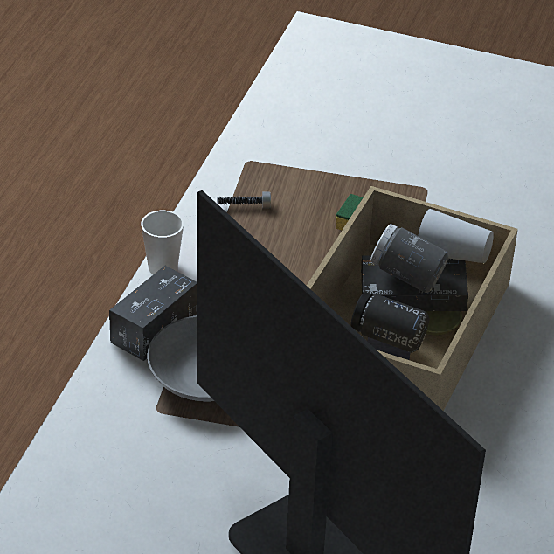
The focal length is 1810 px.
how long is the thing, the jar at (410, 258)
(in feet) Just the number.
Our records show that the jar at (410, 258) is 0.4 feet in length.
0.4
